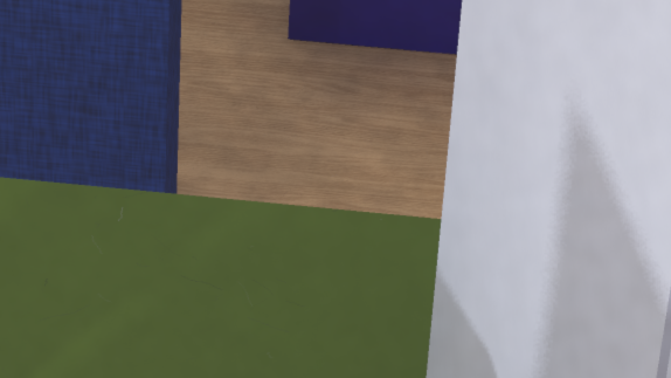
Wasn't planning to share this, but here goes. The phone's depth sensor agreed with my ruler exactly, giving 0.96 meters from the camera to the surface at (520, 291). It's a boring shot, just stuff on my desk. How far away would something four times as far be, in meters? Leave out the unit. 3.84
